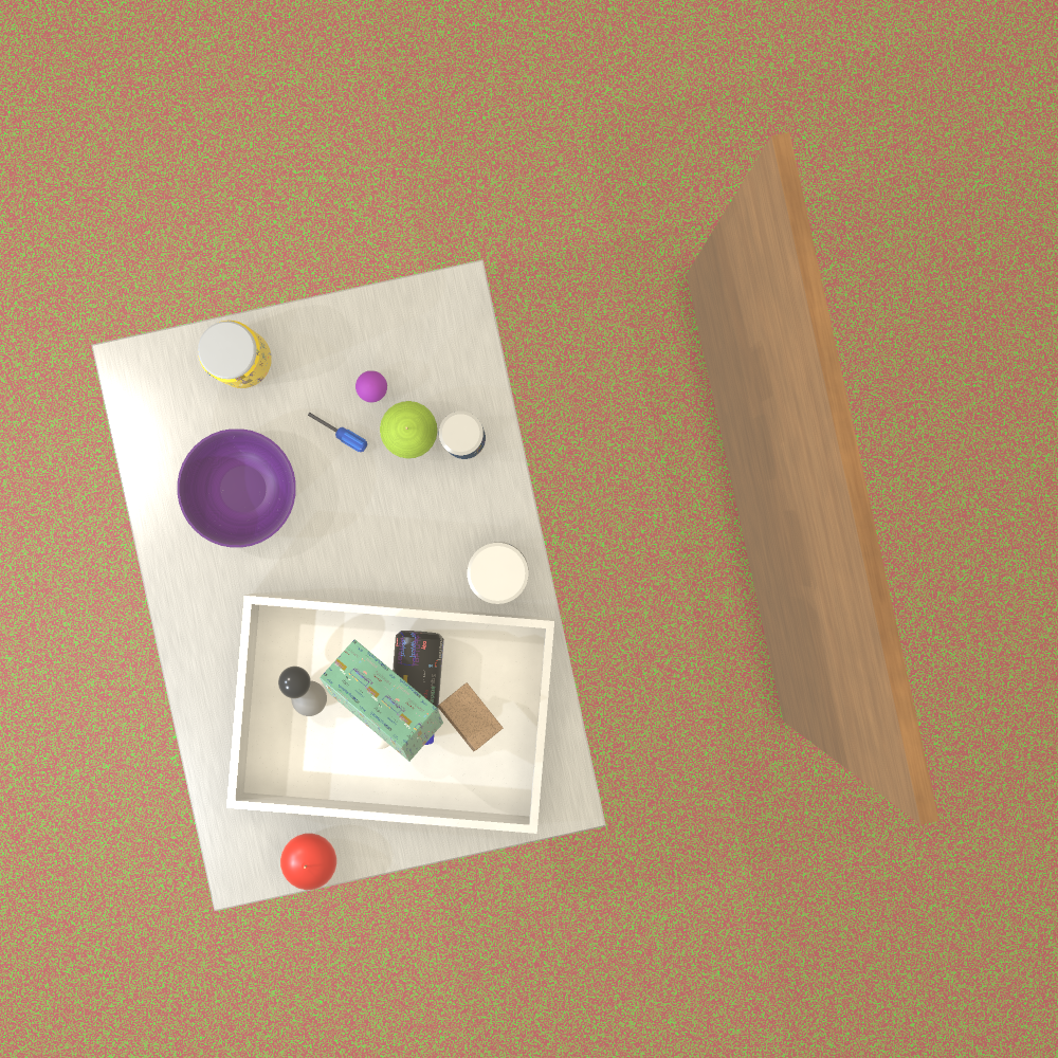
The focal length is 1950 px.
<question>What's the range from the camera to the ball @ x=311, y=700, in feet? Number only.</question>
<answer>7.9</answer>
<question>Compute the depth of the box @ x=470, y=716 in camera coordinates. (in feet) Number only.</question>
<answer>7.8</answer>
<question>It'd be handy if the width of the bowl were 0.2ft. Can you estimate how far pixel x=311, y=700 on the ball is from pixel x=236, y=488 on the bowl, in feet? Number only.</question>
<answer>0.9</answer>
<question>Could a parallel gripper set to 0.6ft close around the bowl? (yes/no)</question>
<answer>yes</answer>
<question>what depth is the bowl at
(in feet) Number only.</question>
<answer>8</answer>
